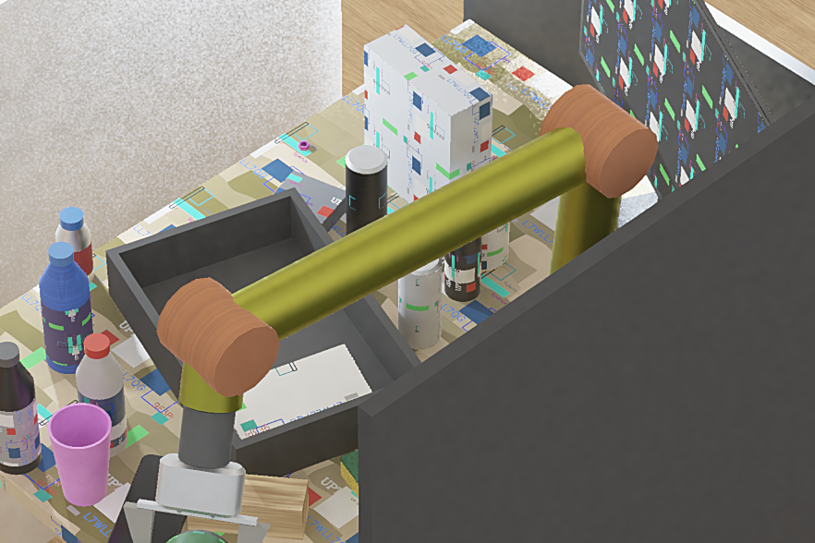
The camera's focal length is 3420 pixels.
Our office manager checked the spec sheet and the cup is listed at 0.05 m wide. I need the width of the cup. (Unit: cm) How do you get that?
True size = 5.0 cm (as stated)
There's nothing to calculate: the width is 5.0 cm.
